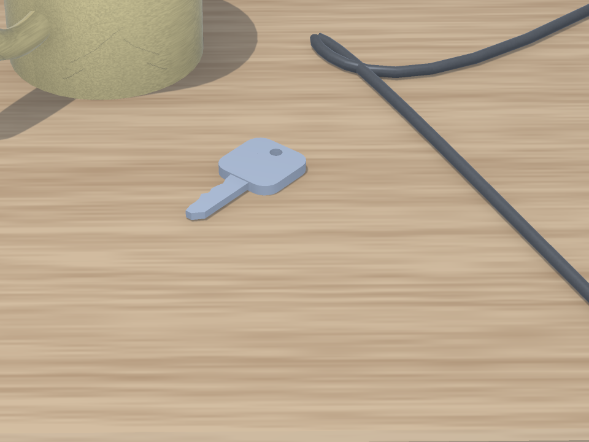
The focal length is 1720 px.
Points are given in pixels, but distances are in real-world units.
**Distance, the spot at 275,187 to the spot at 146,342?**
3.1 inches.

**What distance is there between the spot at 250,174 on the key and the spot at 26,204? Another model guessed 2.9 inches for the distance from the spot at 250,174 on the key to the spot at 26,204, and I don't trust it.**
2.7 inches.

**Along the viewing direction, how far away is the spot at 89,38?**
21.5 inches.

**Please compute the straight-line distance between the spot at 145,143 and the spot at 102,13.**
1.7 inches.

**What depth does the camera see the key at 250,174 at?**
20.4 inches.

